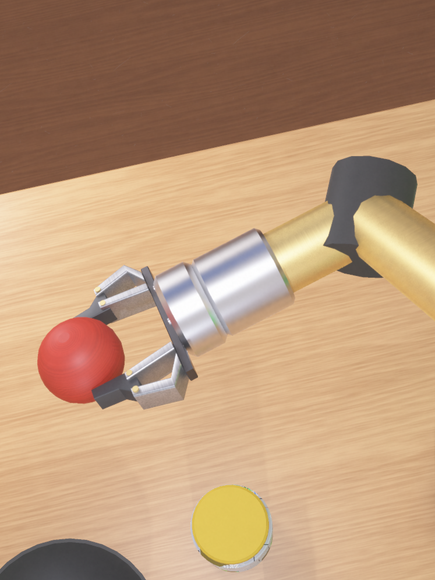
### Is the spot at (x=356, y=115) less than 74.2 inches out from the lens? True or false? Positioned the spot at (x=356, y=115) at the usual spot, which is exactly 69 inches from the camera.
True

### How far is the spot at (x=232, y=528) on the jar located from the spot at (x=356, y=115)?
~47 inches

